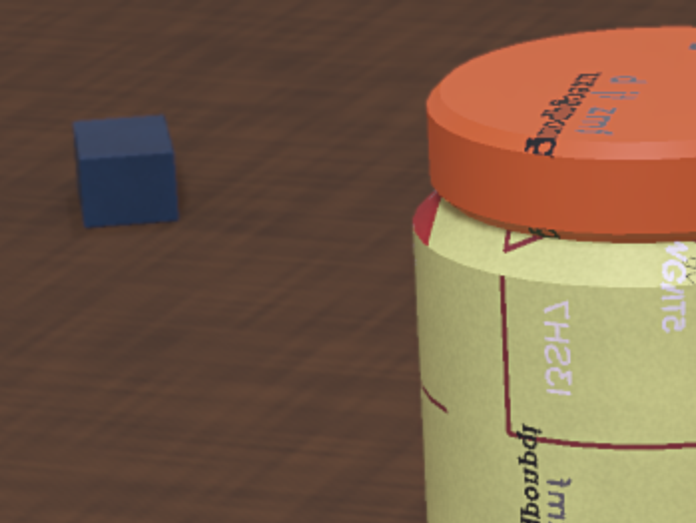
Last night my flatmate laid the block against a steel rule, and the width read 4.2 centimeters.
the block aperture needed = 4.2 centimeters
